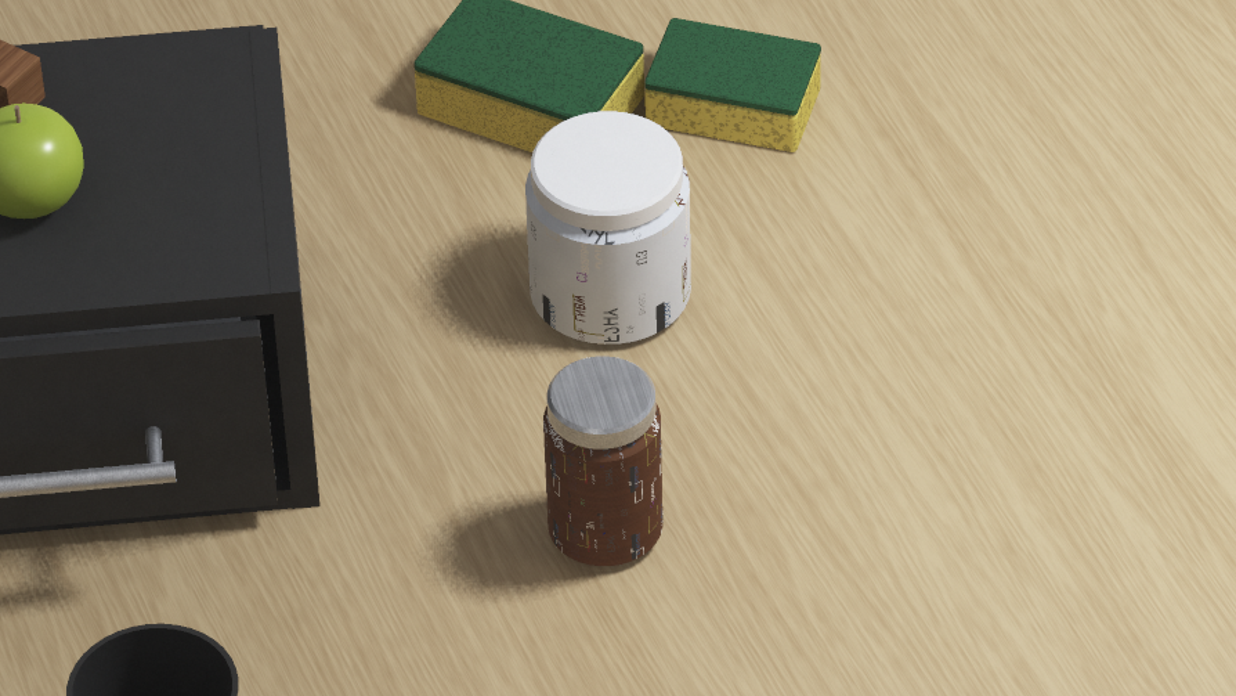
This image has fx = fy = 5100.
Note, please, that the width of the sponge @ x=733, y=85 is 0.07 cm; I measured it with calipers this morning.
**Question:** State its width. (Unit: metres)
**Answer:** That 0.07 cm doesn't fit this picture. I'd estimate 0.07 m.

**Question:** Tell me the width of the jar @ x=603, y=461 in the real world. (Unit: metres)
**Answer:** 0.06 m

